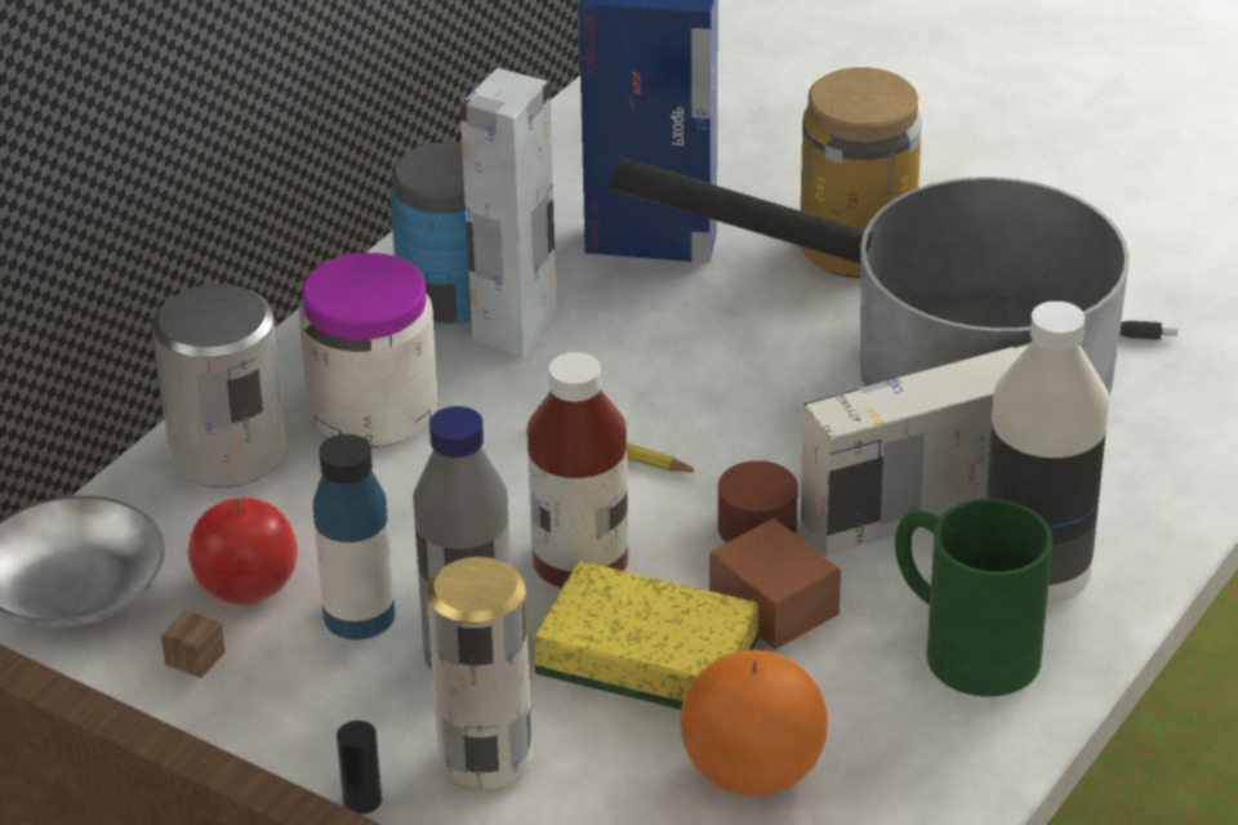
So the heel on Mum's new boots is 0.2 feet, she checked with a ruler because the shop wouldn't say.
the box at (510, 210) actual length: 0.6 feet.
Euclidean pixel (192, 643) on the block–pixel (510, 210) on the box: 1.2 feet.
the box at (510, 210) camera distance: 6.7 feet.
